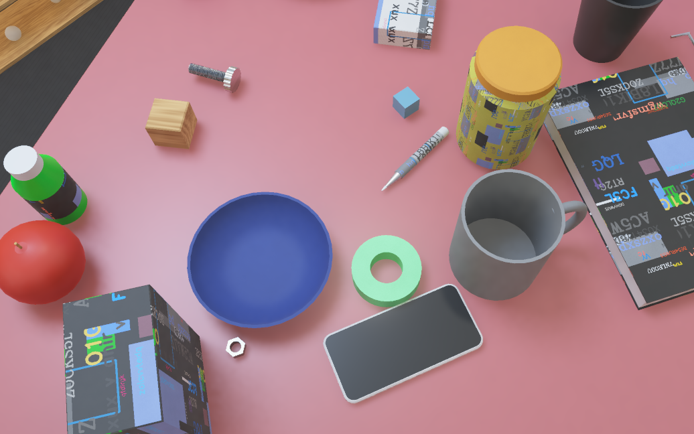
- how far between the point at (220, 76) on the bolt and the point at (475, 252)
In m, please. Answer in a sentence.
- Measured in 3D, the distance from the point at (220, 76) on the bolt to the point at (475, 252) is 0.36 m.
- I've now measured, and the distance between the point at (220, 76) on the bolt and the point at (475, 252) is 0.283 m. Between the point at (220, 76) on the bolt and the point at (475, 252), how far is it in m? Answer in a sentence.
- The point at (220, 76) on the bolt and the point at (475, 252) are 0.283 m apart.
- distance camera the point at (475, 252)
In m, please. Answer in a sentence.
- Measured from the camera, the point at (475, 252) is 0.442 m away.
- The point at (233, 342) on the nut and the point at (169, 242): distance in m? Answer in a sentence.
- Going straight from the point at (233, 342) on the nut to the point at (169, 242) covers 0.102 m.
